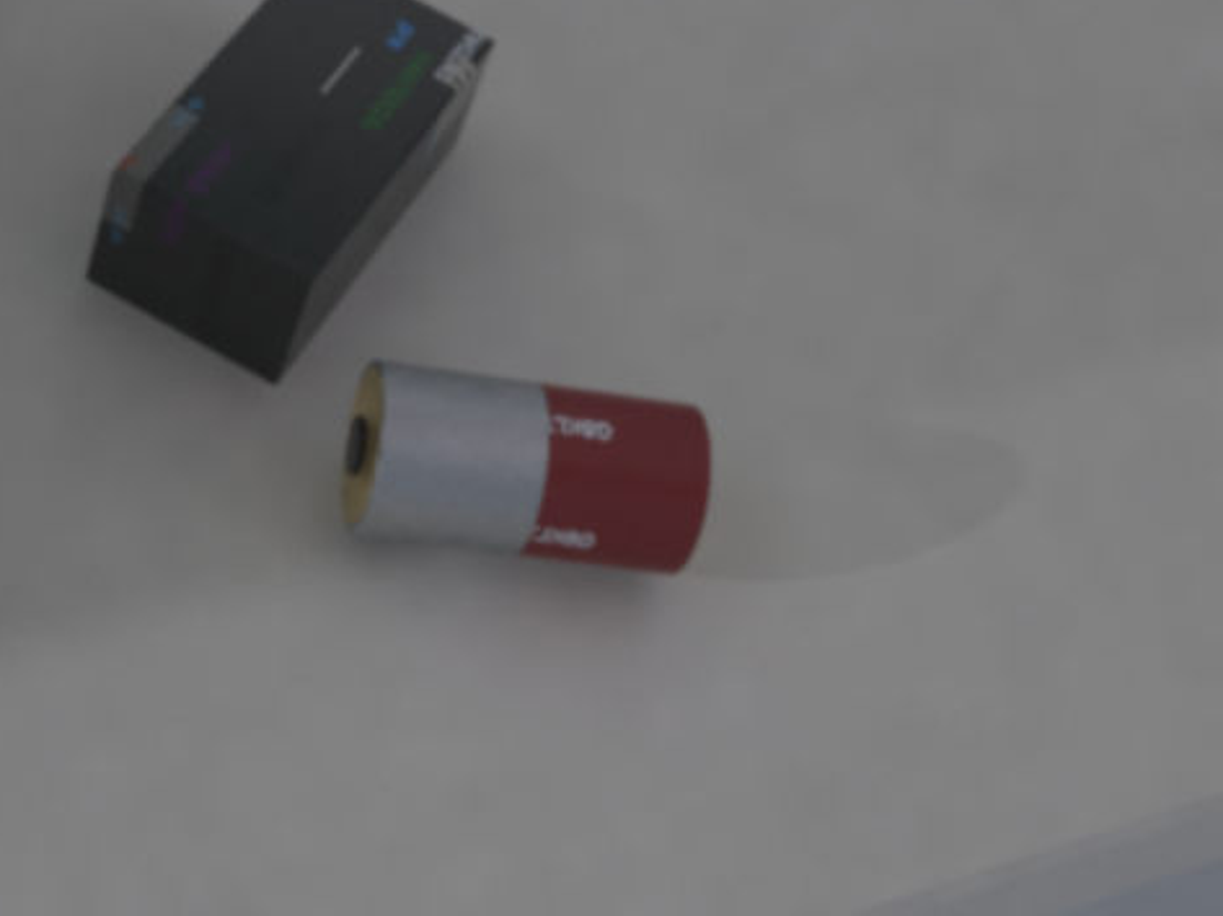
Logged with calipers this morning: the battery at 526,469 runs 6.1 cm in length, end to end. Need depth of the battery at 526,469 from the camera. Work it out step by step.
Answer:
Actual span = 6.1 cm (as stated)
Endpoints: (348, 444), (706, 495)
Apparent span = √((706 − 348)² + (495 − 444)²) = 362 px
Focal length ≈ 2540 px
Distance from the camera = focal length × actual span / apparent span = 2540 × 6.1 / 362 = 42.8 cm
